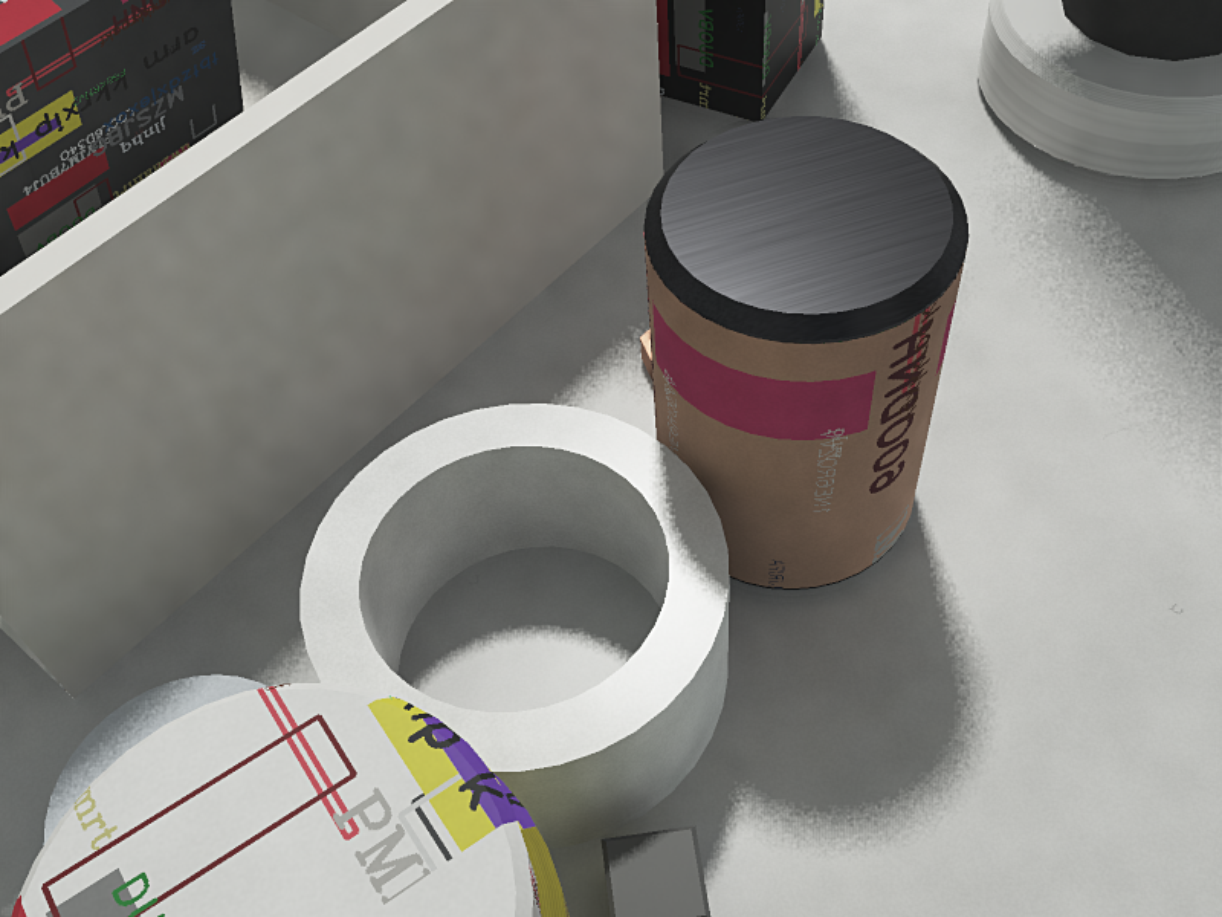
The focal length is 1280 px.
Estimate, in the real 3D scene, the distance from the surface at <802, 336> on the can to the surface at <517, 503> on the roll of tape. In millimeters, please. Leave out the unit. 113
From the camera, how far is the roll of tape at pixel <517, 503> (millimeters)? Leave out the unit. 356
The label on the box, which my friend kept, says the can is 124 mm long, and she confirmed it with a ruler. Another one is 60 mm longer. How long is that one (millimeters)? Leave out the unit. 184
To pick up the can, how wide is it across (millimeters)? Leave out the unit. 71
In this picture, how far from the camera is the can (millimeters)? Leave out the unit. 274
